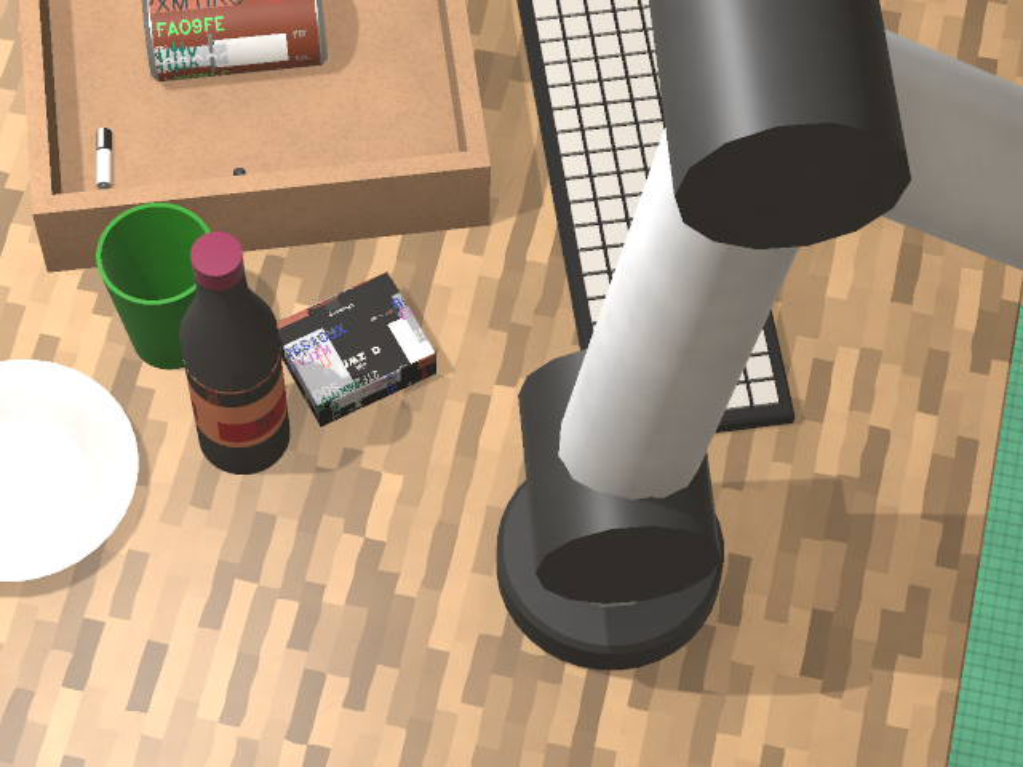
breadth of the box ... 0.1 meters
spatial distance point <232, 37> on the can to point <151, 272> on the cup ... 0.2 meters
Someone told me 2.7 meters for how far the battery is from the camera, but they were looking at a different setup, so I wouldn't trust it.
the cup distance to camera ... 1.9 meters
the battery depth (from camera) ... 1.9 meters
